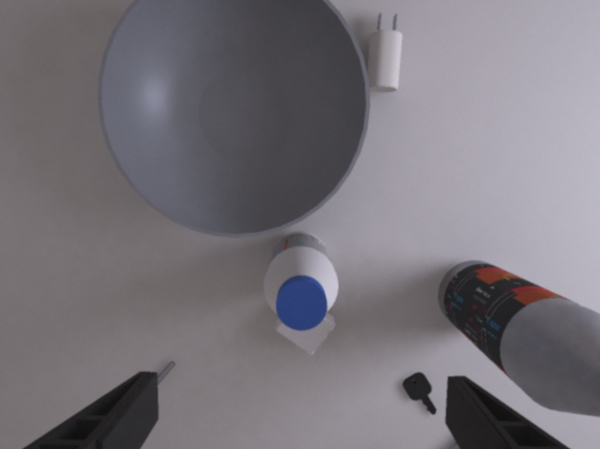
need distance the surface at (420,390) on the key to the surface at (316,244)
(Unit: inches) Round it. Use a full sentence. The direct distance between the surface at (420,390) on the key and the surface at (316,244) works out to 7 inches.
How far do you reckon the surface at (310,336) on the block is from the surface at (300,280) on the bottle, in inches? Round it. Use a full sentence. From the surface at (310,336) on the block to the surface at (300,280) on the bottle it is 5 inches.
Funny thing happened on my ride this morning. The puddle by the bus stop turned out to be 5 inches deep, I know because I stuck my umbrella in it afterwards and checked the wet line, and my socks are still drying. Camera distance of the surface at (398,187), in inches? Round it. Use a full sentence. The z-distance from the camera to the surface at (398,187) is 14 inches.
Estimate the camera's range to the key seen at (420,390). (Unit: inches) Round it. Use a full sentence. The scene depth at the key seen at (420,390) is 15 inches.
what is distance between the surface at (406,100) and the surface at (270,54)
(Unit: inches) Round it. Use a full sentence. The 3D distance between the surface at (406,100) and the surface at (270,54) comes to 5 inches.
